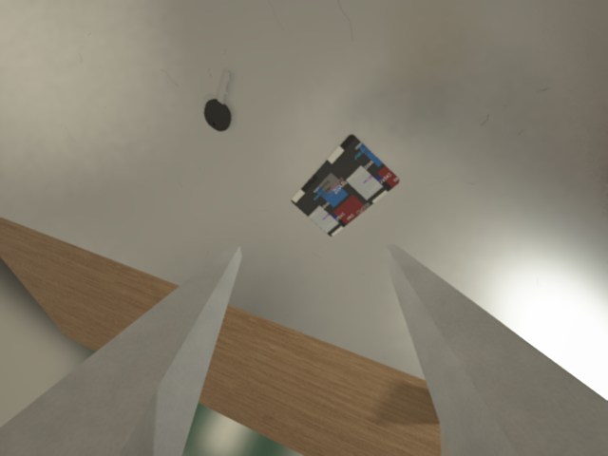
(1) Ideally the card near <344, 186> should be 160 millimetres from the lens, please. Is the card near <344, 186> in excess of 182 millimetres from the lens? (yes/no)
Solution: Yes
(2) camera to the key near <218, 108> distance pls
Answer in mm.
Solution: 223 millimetres
